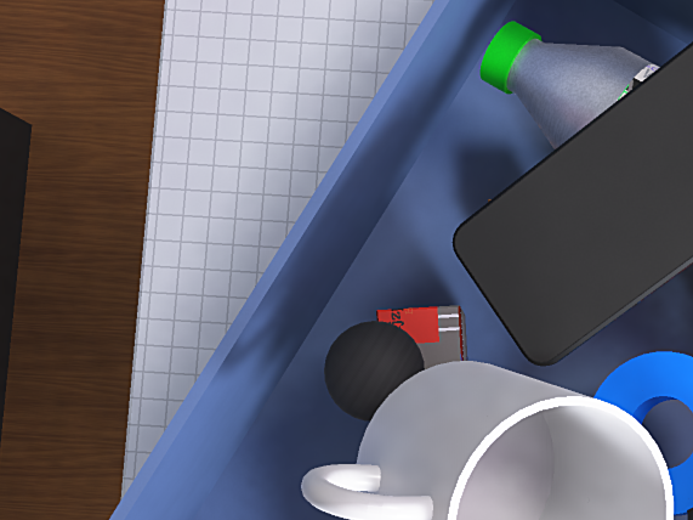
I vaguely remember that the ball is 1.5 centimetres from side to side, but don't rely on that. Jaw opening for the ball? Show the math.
Distance from the camera ≈ 57.0 cm
Edge pixels: (333, 398), (404, 331)
Span in the image = sqrt((404 - 333)^2 + (398 - 331)^2) = 98 px
Focal length ≈ 1400 px
Actual span = distance from the camera * span in the image / focal length = 57.0 * 98 / 1400 = 4.0 cm
